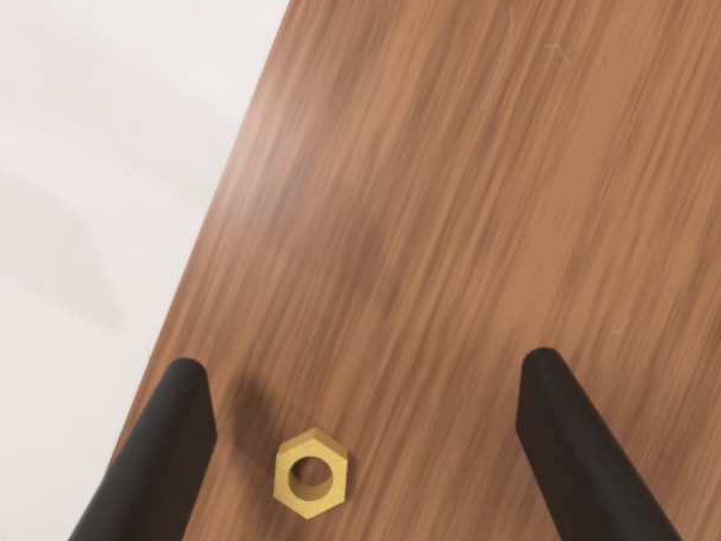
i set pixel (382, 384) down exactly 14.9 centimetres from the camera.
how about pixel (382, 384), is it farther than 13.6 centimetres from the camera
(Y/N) Y
